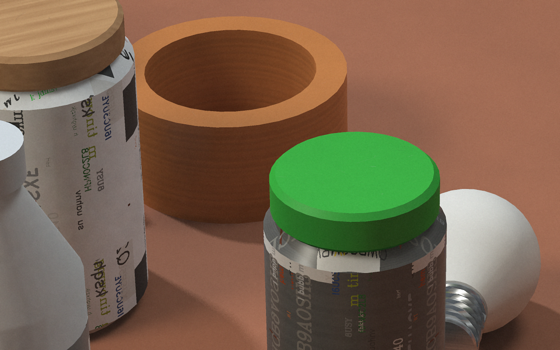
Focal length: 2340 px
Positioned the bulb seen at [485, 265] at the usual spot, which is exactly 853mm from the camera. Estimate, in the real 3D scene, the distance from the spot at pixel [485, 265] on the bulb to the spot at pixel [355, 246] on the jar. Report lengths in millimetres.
151mm
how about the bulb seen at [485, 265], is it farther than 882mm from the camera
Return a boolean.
false
